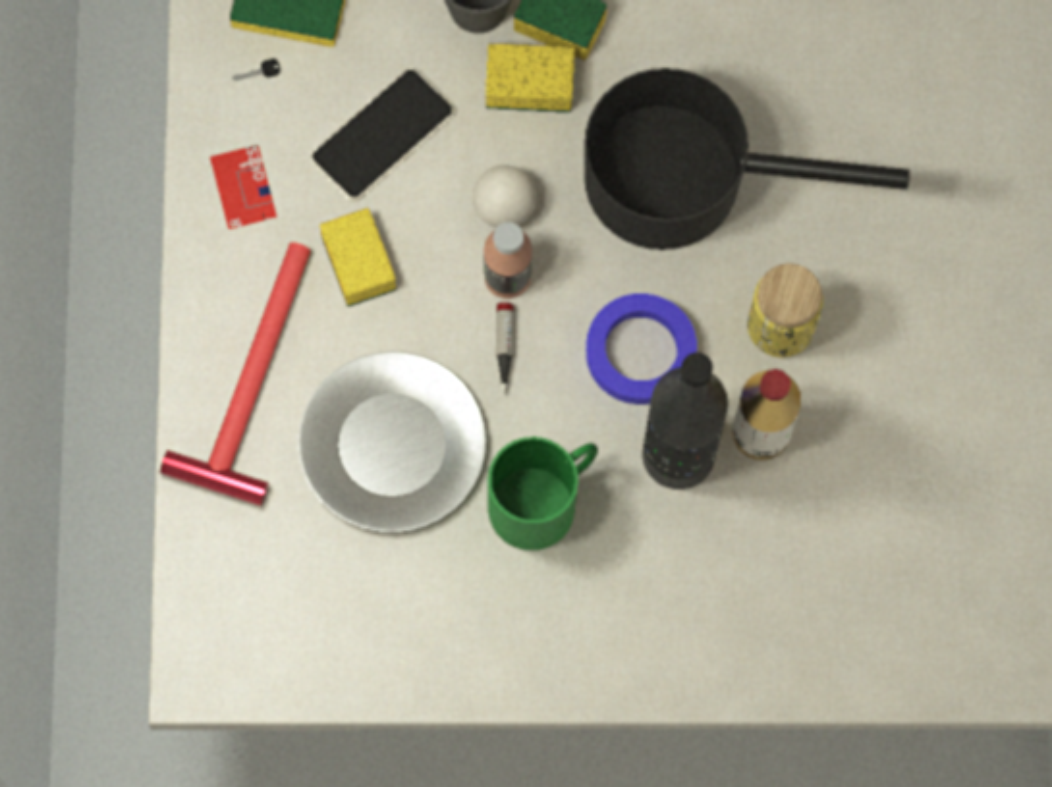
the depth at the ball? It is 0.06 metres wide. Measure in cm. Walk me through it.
Real size = 6.0 cm (given)
Edges: (473, 195), (535, 195)
Apparent size = 535 - 473 = 62 px
Focal length ≈ 3160 px
Depth = focal length * real size / apparent size = 3160 * 6.0 / 62 = 305.8 cm
